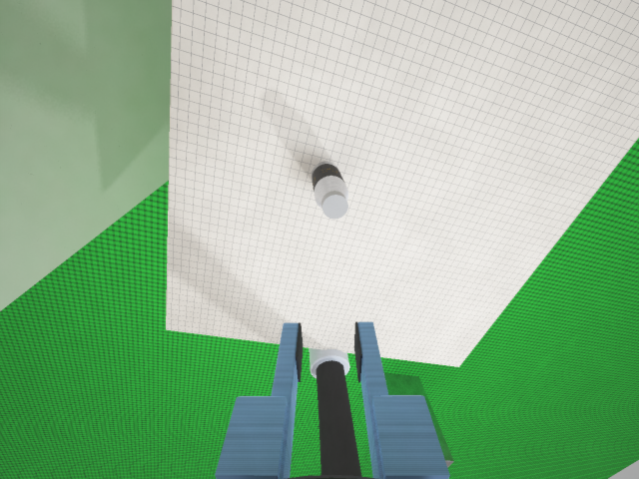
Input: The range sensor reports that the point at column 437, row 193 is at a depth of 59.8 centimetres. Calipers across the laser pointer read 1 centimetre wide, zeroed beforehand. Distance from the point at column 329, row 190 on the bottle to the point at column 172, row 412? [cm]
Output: 324.6 centimetres
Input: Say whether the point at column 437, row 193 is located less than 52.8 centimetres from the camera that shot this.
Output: no
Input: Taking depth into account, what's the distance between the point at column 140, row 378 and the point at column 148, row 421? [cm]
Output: 68.6 centimetres
